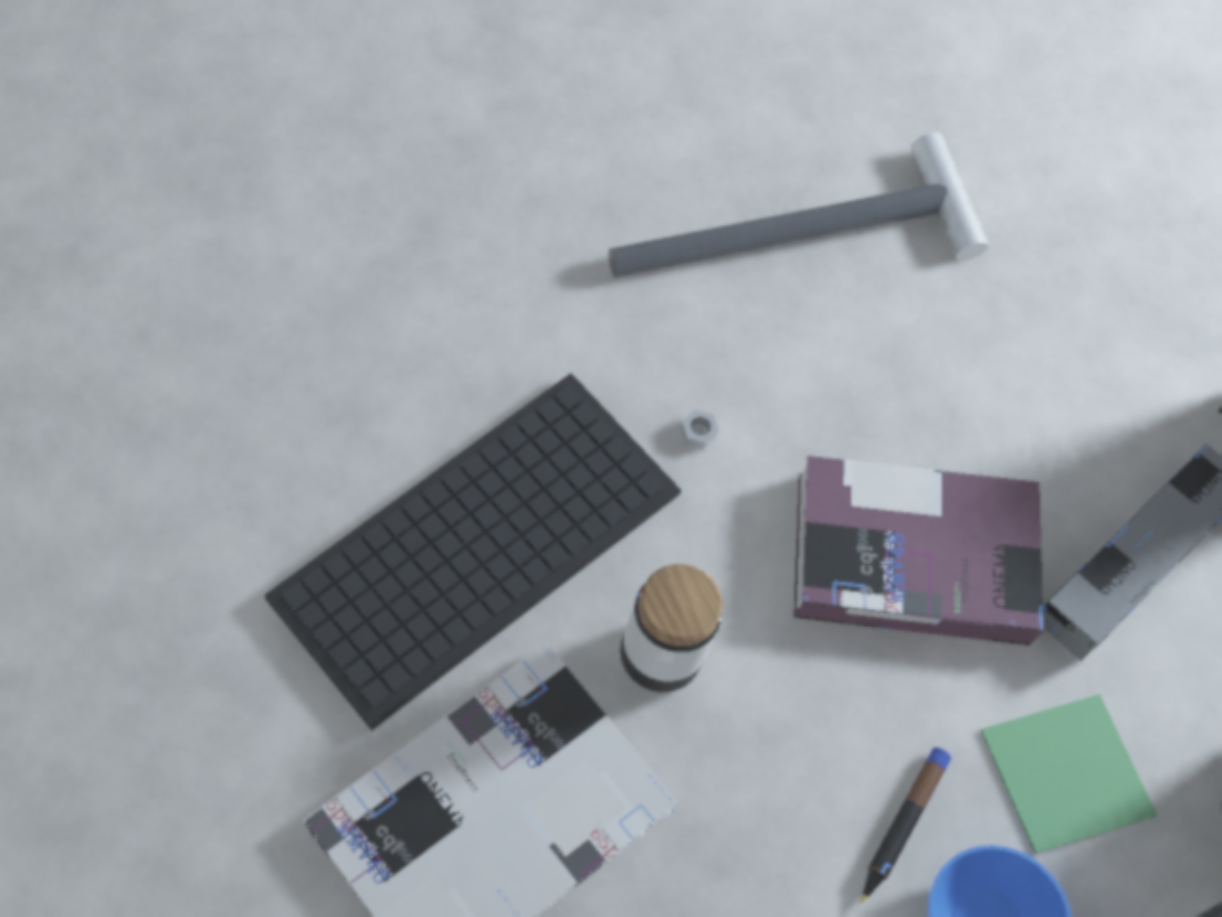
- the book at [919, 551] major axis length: 0.6 feet
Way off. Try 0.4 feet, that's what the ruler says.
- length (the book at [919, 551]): 0.4 feet
